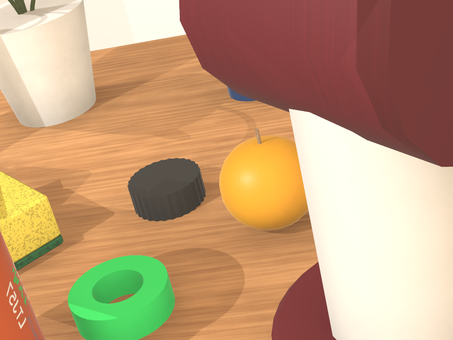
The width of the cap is 5 cm.
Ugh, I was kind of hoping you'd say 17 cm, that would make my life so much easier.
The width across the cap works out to 5 cm.
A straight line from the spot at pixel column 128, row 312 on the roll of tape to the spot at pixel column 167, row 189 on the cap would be 13 cm long.
